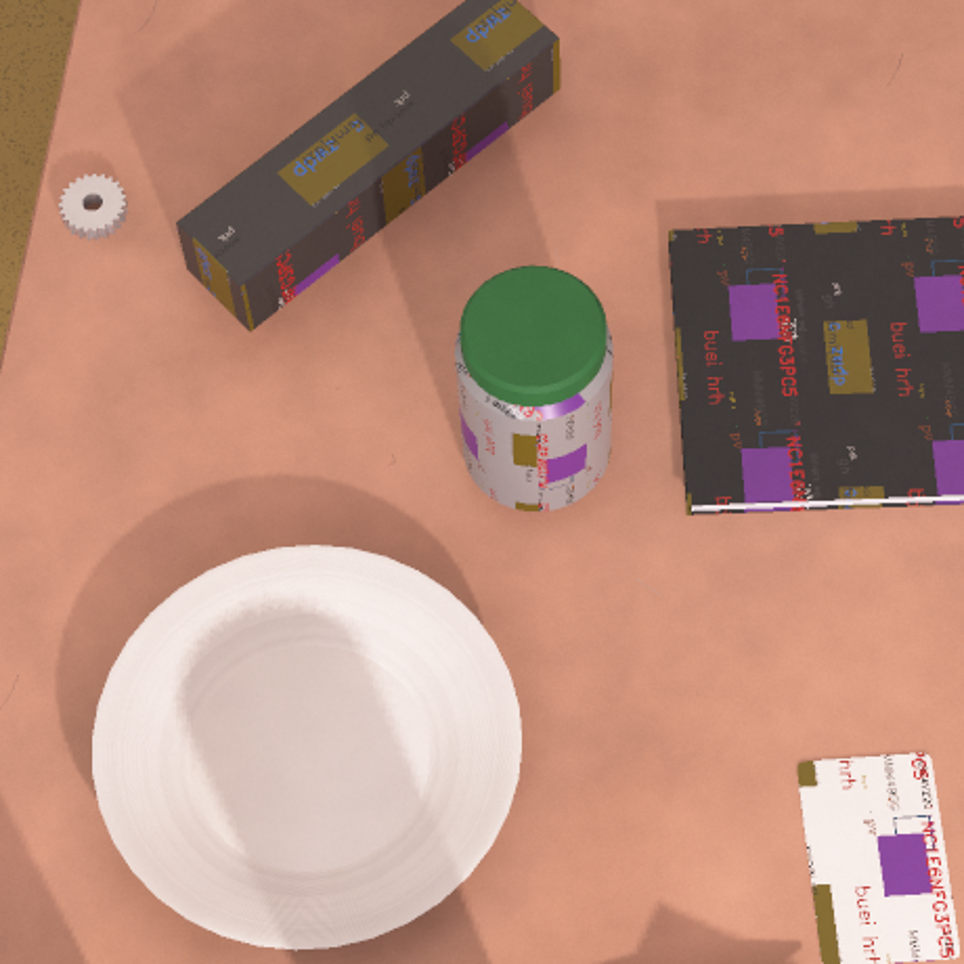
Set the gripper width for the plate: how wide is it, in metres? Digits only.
0.174

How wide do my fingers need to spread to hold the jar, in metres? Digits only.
0.061

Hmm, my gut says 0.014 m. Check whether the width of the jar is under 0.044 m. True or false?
false

